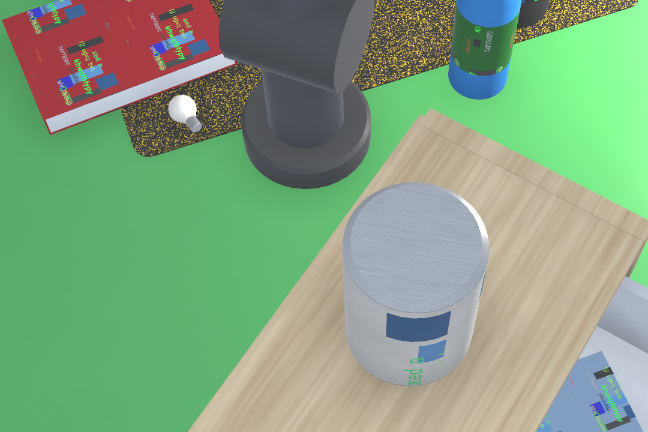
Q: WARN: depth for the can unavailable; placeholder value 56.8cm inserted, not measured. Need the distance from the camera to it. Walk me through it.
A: Physical span ≈ 7.2 cm
Edges: (343, 286), (483, 281)
Span in pixels = sqrt((483 - 343)^2 + (286 - 281)^2) = 140 px
Focal length ≈ 1110 px
Depth = focal length * physical span / span in pixels = 1110 * 7.2 / 140 = 57.1 cm
